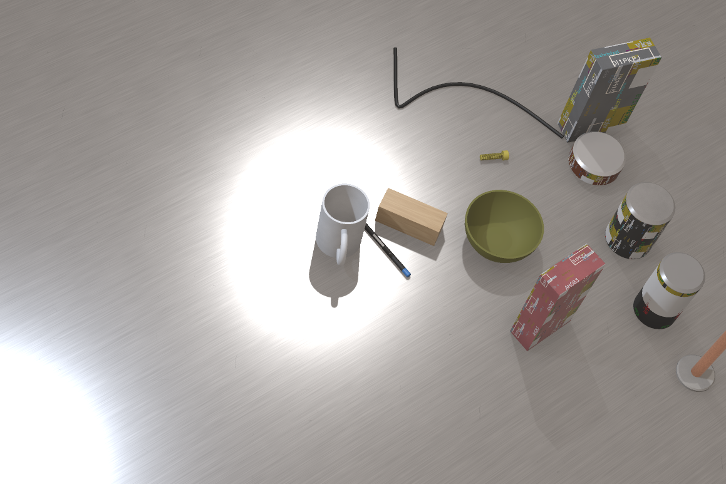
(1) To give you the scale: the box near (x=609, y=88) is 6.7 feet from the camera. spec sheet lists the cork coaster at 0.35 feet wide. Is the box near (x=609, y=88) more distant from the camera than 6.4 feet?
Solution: yes
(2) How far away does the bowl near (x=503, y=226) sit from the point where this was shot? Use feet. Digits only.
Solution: 6.7
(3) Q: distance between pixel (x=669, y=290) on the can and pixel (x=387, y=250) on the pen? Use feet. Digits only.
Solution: 1.5
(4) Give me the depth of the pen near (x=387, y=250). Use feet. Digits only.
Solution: 6.5
